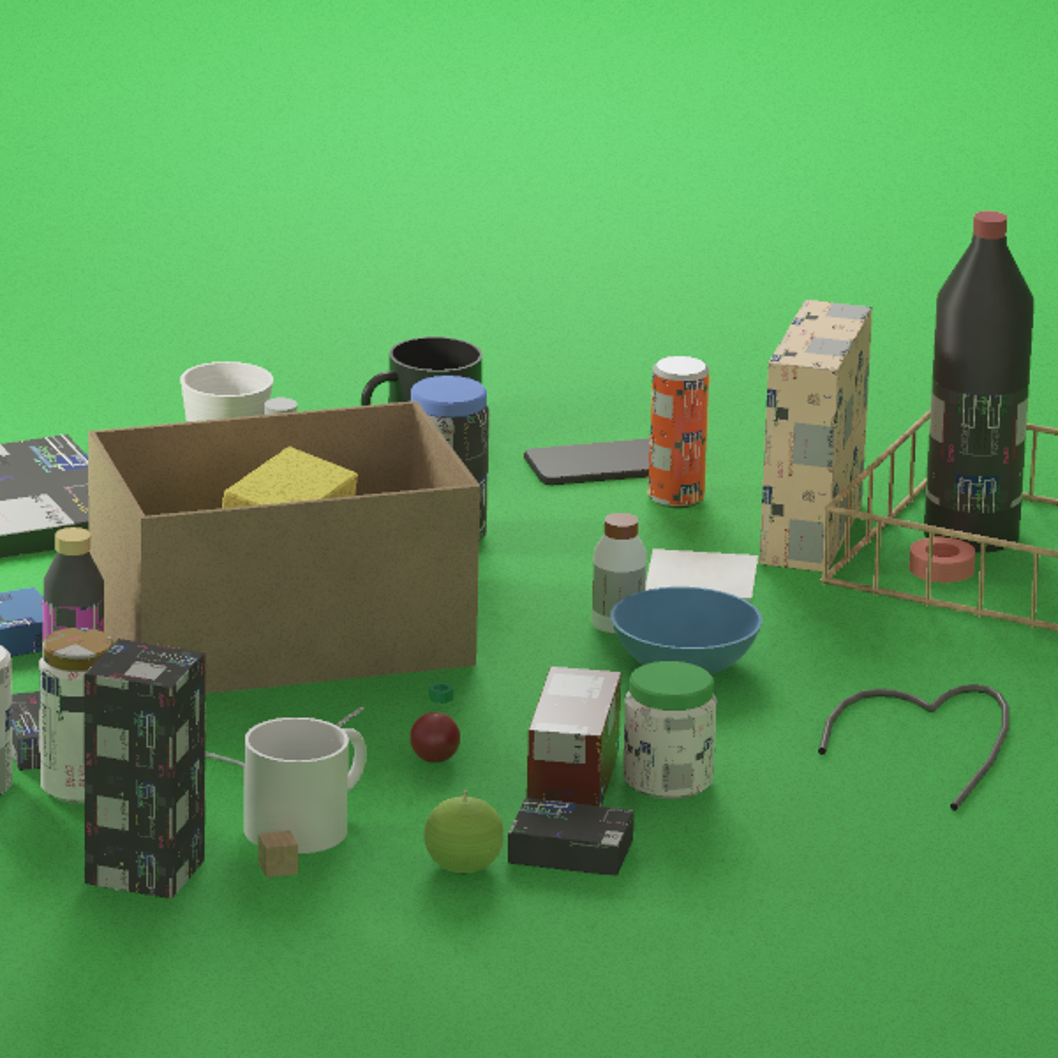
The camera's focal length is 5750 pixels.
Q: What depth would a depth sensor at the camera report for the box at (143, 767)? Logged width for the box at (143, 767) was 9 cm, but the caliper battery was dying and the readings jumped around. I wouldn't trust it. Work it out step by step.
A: Real span ≈ 9.7 cm
Endpoints: (84, 768), (202, 769)
Span in pixels = √((202 − 84)² + (769 − 768)²) = 118 px
Distance = focal length × real span / span in pixels = 5750 × 9.7 / 118 = 472.7 cm
